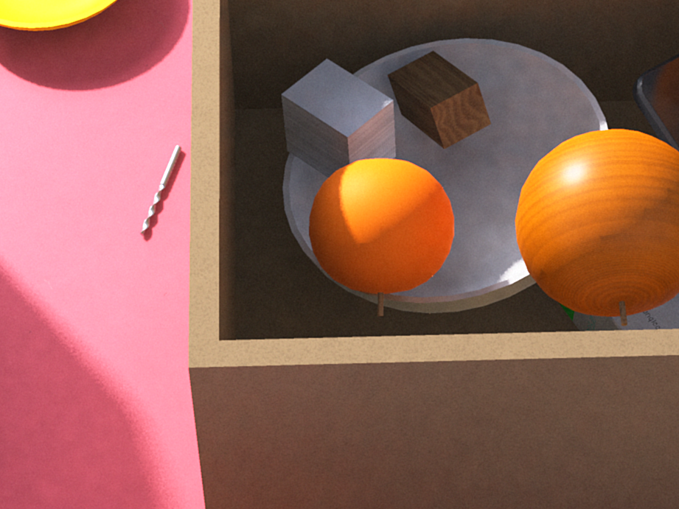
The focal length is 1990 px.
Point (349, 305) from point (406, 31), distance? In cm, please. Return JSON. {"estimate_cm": 13.7}
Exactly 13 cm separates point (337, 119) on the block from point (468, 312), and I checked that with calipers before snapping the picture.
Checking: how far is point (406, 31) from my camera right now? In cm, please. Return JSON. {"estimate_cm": 101.8}
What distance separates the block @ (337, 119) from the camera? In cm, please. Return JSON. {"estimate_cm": 93.5}
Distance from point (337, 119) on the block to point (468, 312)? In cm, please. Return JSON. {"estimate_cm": 13}
